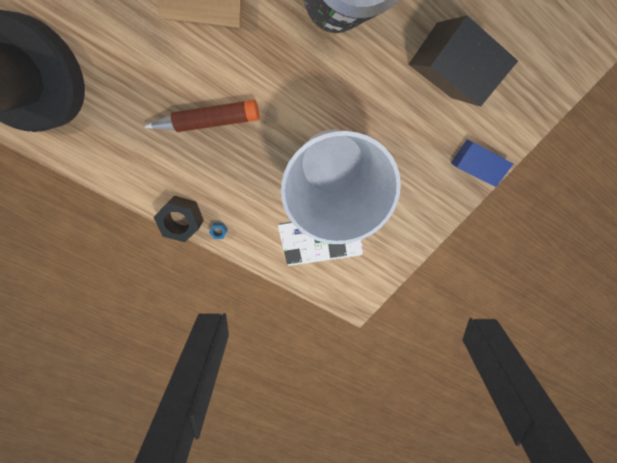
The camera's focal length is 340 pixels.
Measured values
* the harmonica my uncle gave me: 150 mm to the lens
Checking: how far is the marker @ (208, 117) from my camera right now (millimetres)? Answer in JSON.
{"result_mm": 289}
